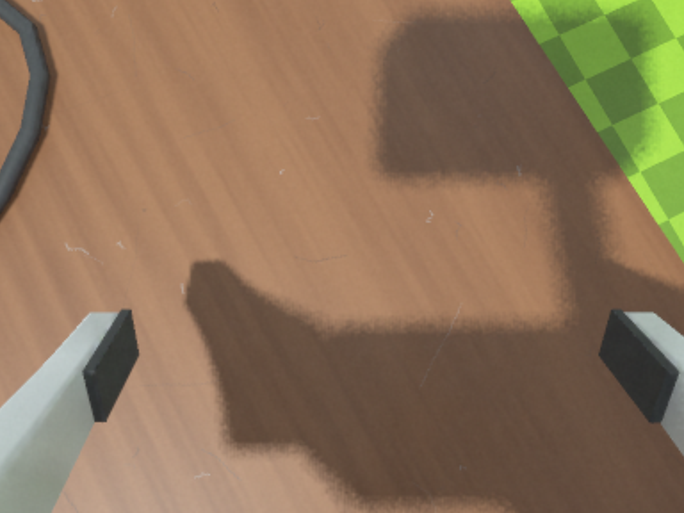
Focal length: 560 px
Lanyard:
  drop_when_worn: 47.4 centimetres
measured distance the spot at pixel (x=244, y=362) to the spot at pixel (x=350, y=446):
3.6 centimetres.
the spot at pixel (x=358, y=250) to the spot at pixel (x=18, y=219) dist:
9.5 centimetres.
